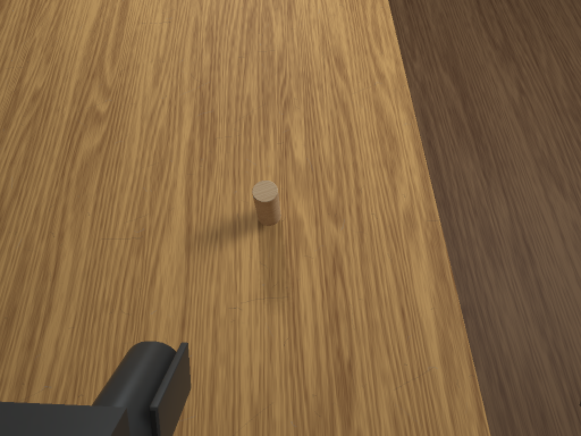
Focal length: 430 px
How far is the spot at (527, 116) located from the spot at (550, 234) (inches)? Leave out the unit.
15.8
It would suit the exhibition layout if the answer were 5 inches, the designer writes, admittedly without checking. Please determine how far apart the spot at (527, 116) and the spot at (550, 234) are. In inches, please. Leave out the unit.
15.8
